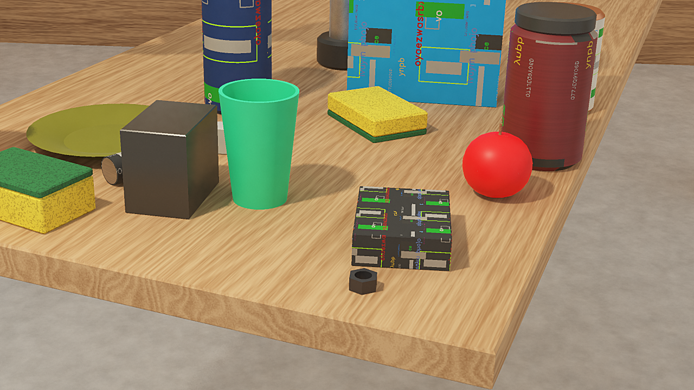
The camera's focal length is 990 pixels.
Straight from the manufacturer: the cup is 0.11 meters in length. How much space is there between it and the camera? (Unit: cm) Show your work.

Actual span = 11.0 cm (as stated)
Edge pixels: (258, 78), (258, 209)
Apparent span = 209 - 78 = 131 px
Distance from the camera = focal length * actual span / apparent span = 990 * 11.0 / 131 = 83.1 cm
